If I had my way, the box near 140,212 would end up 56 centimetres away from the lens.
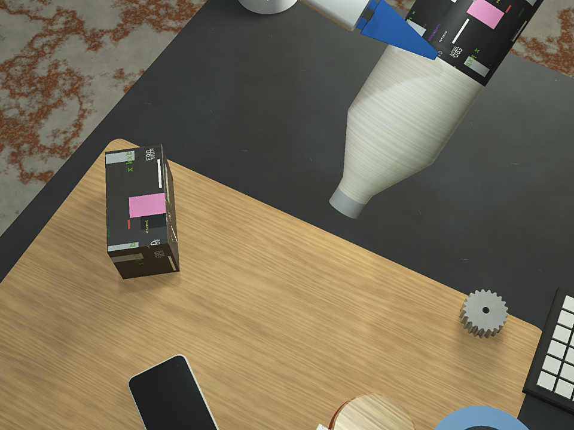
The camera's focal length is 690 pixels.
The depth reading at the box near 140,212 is 77.2 centimetres.
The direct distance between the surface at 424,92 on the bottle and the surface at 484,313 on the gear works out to 30.8 centimetres.
